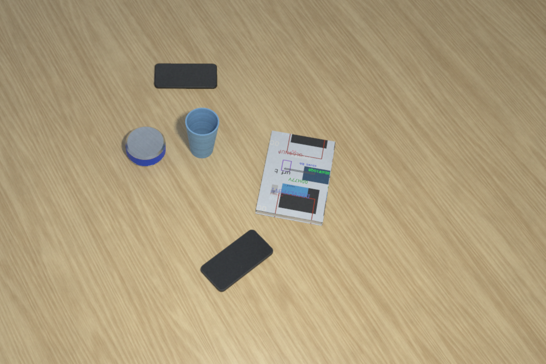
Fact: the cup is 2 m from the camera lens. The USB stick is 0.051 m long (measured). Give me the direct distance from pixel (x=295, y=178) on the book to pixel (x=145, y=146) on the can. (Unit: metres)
0.3
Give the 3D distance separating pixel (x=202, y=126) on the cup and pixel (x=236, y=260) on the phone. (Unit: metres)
0.3
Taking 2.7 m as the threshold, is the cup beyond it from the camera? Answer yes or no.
No
